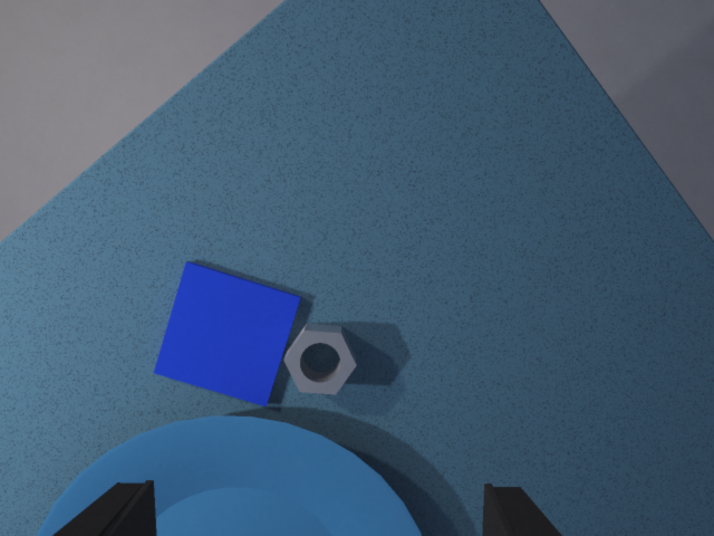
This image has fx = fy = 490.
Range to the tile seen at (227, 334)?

30.7 centimetres

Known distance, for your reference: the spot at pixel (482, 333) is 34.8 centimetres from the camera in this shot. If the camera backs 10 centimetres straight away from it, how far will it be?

44.8 centimetres

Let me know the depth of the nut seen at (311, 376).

33.2 centimetres

